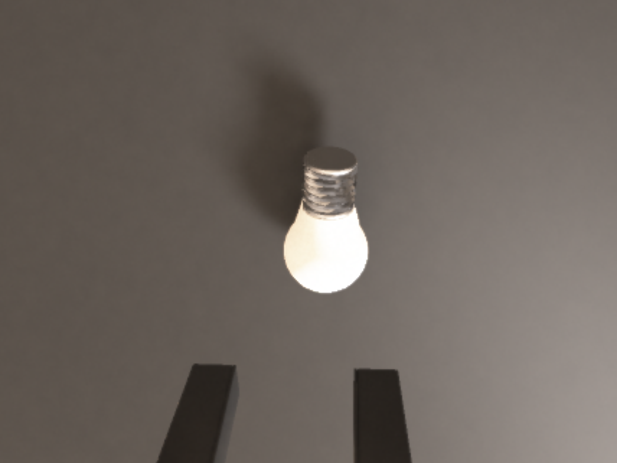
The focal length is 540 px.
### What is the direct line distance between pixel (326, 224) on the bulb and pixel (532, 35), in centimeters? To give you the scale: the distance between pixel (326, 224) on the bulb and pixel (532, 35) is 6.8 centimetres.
It comes to 6.8 centimeters.

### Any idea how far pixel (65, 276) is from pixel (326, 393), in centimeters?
Straight line: 10.2 centimeters.

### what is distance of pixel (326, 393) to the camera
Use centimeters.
It's 20.8 centimeters away.

